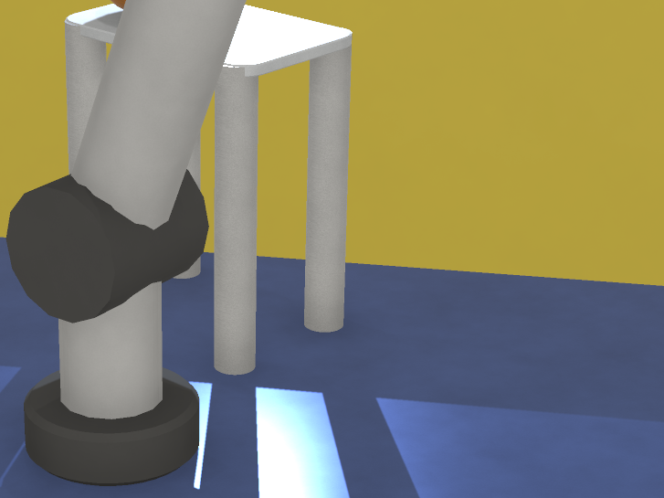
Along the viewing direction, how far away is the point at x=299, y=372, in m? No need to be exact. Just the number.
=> 1.3
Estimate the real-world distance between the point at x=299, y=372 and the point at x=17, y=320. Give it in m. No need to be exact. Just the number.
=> 0.2
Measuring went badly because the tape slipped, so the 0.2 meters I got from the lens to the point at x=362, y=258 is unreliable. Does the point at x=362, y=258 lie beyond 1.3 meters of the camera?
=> yes
